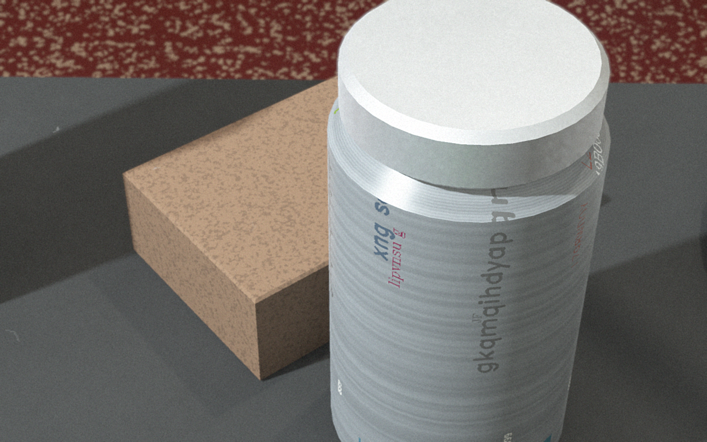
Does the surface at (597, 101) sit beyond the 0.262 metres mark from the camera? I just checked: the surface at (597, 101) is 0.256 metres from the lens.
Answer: No
